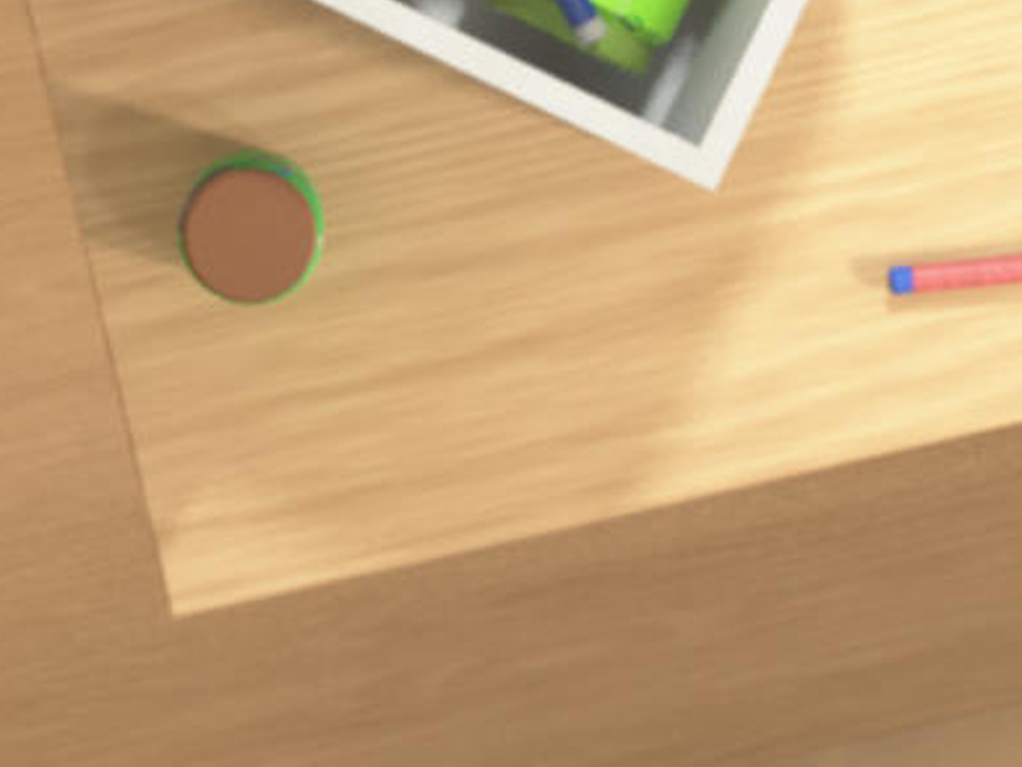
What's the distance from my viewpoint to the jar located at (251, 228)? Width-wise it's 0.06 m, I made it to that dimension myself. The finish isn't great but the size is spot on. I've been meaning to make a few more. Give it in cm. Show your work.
Real span ≈ 6.0 cm, as given
Endpoints: (178, 226), (321, 226)
Apparent span = 321 − 178 = 143 px
Focal length ≈ 3610 px
Distance = focal length × real span / apparent span = 3610 × 6.0 / 143 = 151.5 cm
